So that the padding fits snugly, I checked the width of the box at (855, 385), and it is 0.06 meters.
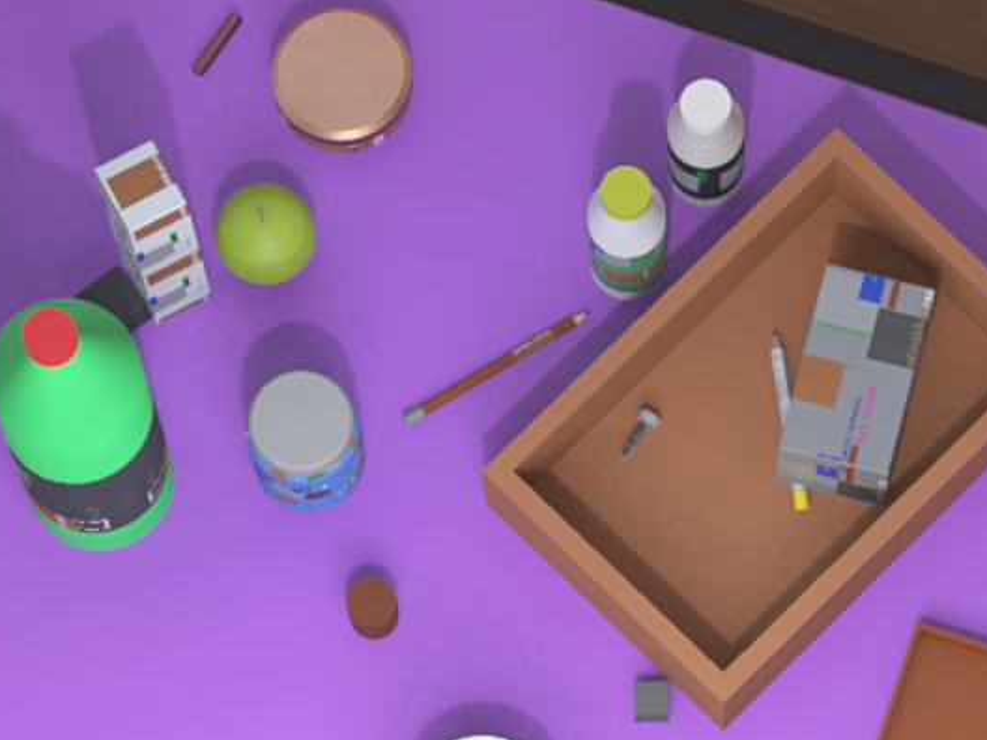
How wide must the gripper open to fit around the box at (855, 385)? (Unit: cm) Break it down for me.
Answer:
Real size = 6.0 cm, as given
Answer: 6.0 cm
